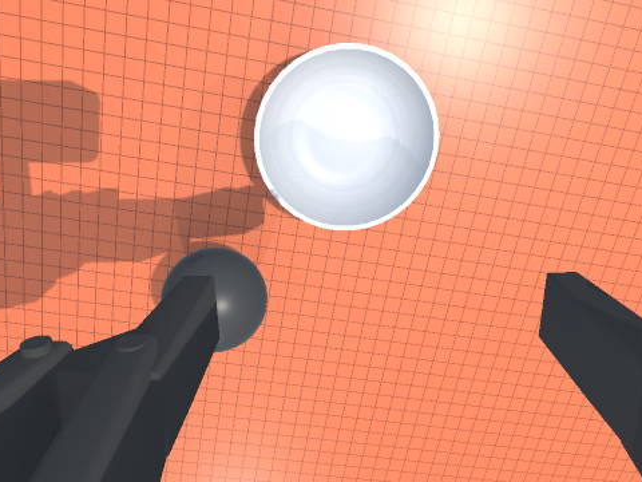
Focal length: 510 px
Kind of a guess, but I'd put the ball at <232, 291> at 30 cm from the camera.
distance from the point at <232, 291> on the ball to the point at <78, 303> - 13.4 cm.
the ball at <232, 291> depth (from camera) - 29.6 cm.
